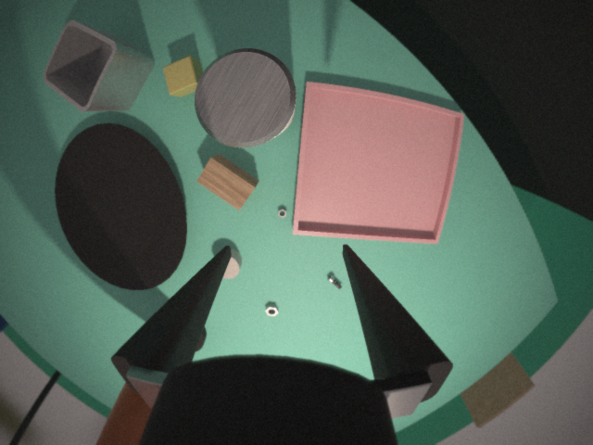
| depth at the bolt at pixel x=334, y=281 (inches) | 13.3 |
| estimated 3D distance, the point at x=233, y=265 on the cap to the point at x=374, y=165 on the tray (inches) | 8.1 |
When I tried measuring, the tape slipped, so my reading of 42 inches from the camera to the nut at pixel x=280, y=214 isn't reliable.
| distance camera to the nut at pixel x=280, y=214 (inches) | 12.1 |
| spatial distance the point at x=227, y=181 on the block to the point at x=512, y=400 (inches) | 69 |
